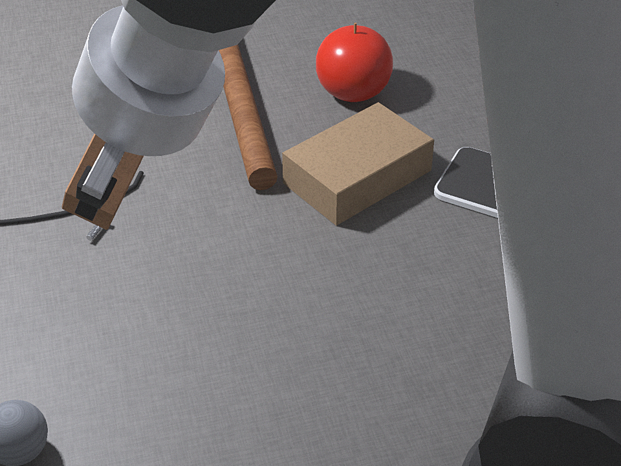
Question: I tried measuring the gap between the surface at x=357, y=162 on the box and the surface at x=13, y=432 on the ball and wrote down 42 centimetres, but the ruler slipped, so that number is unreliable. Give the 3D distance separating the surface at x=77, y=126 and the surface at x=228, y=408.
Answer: 36 centimetres.

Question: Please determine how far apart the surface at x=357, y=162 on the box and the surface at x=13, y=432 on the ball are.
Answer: 35 centimetres.

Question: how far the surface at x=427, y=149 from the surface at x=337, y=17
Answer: 26 centimetres.

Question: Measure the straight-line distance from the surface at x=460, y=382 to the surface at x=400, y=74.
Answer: 38 centimetres.

